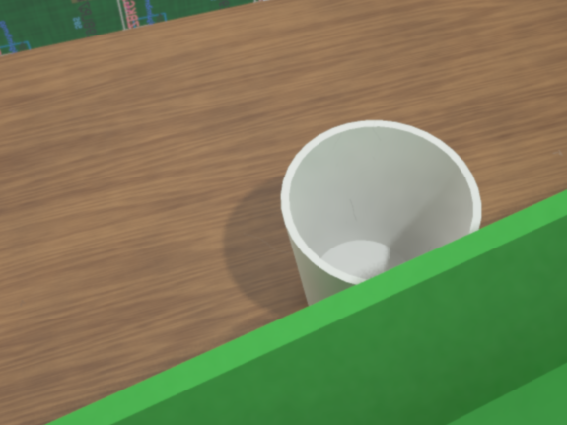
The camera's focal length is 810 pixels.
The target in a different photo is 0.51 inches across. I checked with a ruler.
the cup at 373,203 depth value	14 inches
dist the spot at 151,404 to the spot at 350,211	8 inches
